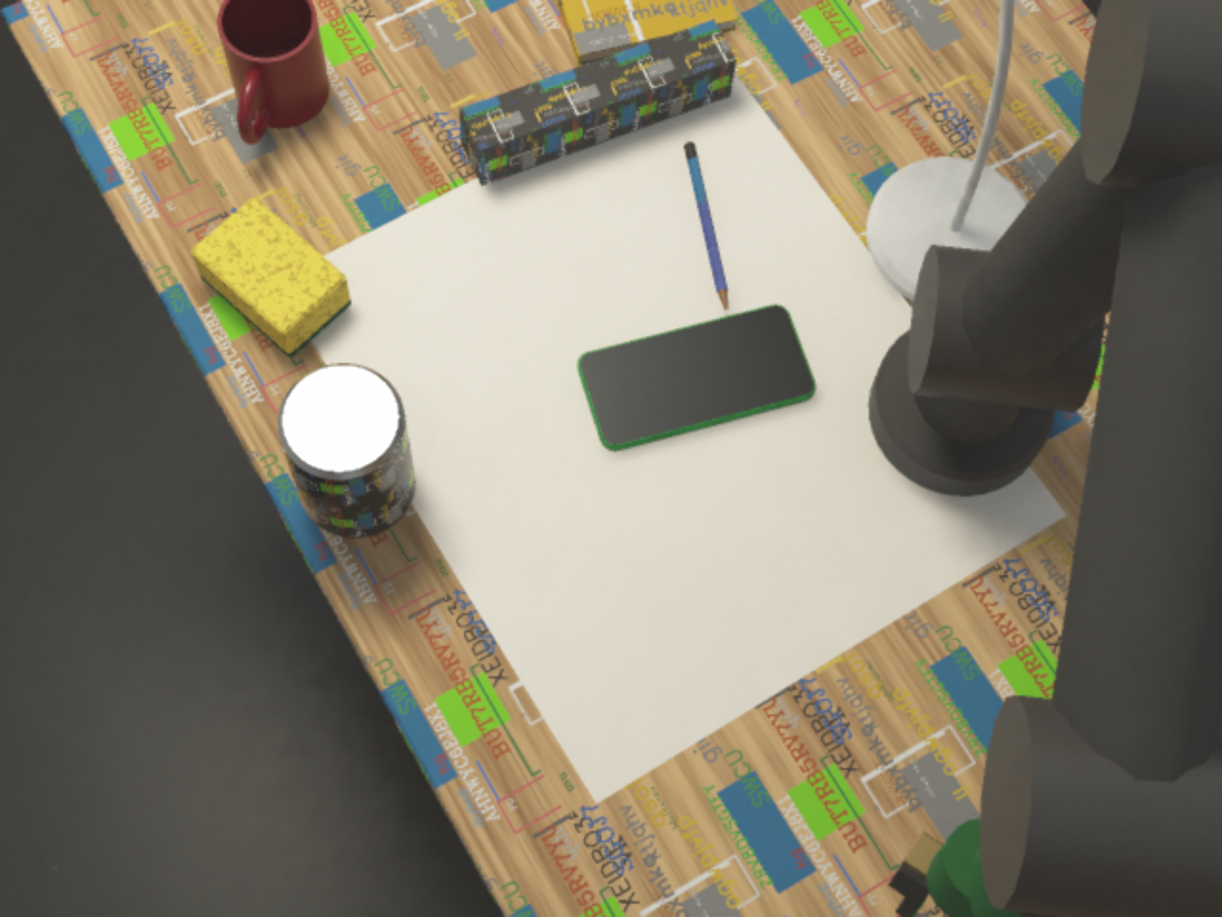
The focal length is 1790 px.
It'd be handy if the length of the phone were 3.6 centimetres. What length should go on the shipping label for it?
14.7 centimetres
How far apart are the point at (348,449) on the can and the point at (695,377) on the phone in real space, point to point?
25.4 centimetres
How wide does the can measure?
7.2 centimetres
